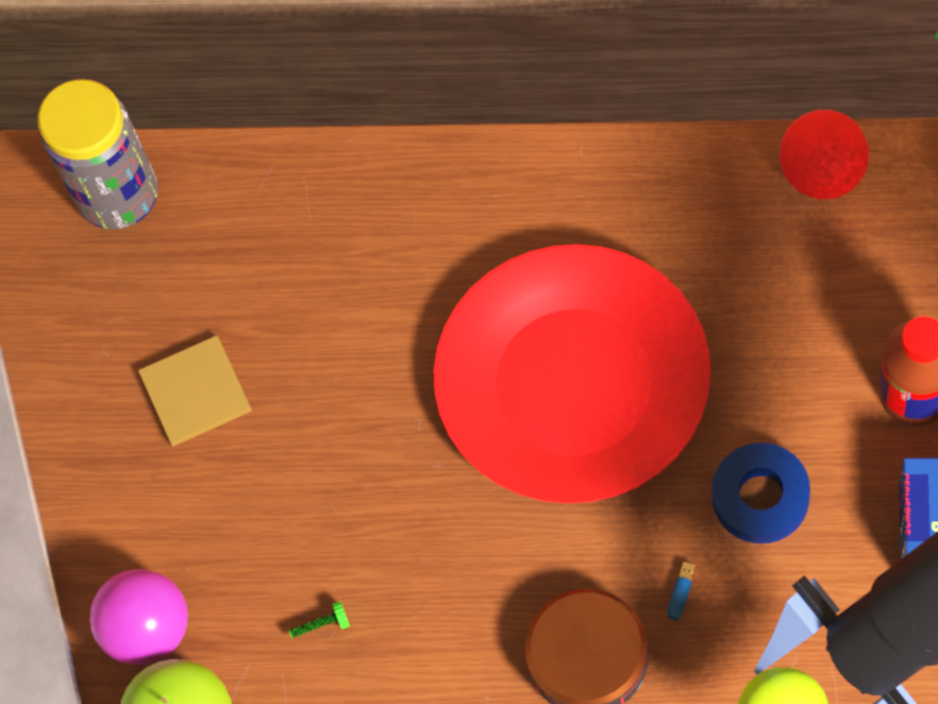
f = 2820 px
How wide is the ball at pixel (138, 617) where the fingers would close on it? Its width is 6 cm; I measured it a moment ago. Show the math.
Actual size = 6.0 cm (from the question)
No estimate is needed, so the answer is 6.0 cm.
